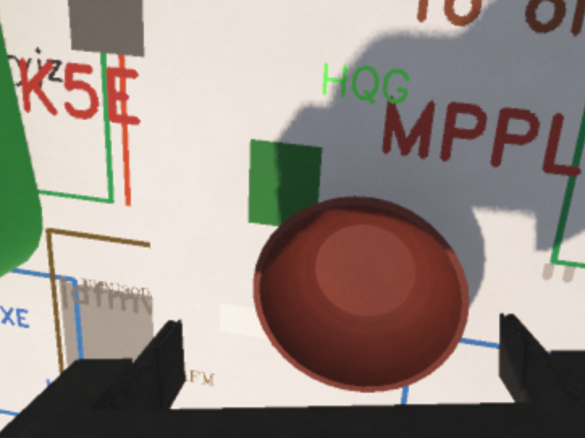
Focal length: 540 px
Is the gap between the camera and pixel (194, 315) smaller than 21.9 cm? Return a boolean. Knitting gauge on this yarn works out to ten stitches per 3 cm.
false
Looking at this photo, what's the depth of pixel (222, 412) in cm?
9.5 cm
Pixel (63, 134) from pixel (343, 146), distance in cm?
13.4 cm
